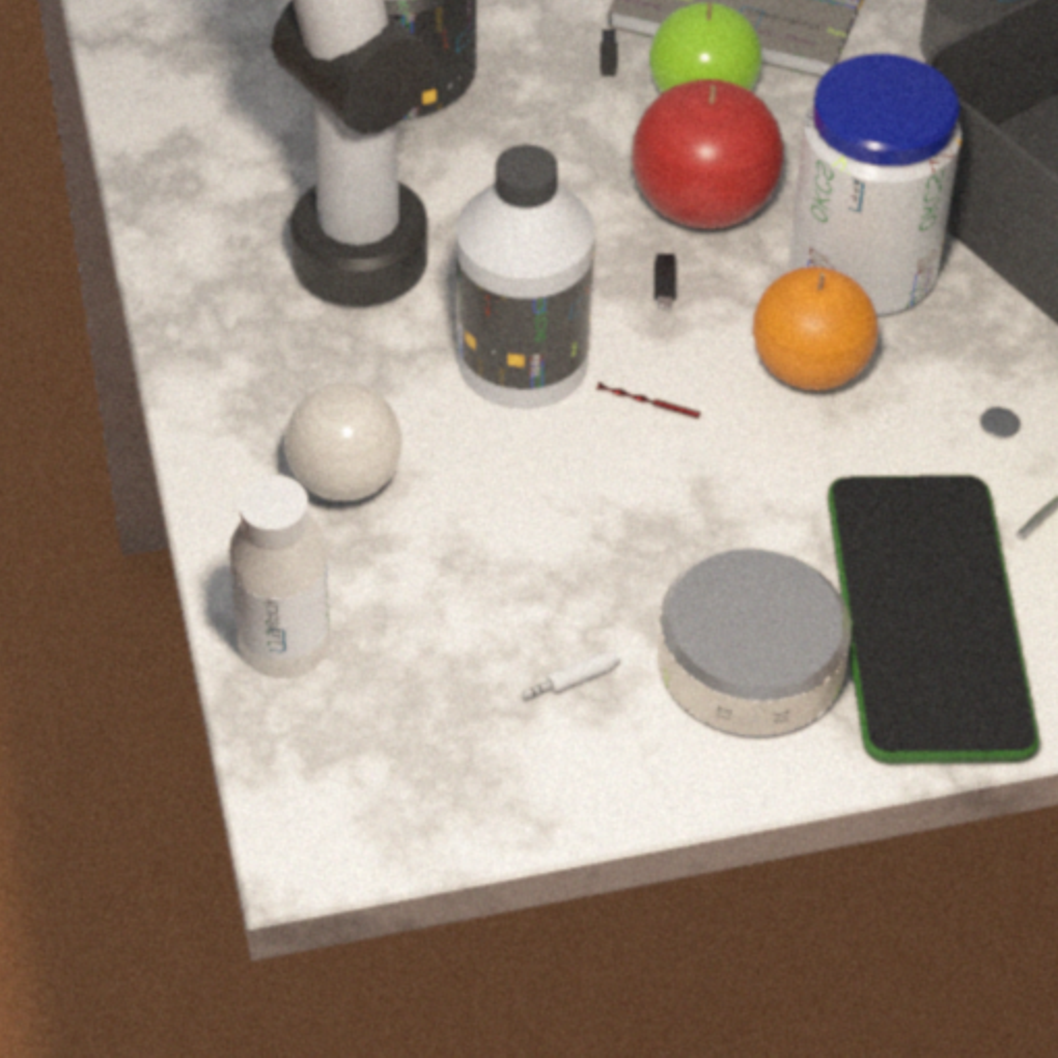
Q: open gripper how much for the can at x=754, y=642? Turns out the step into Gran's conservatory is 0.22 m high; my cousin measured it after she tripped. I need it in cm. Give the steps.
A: Distance from the camera ≈ 122.8 cm
Edge pixels: (658, 642), (849, 642)
Span in pixels = 849 − 658 = 191 px
Focal length ≈ 2760 px
True span = distance from the camera × span in pixels / focal length = 122.8 × 191 / 2760 = 8.5 cm
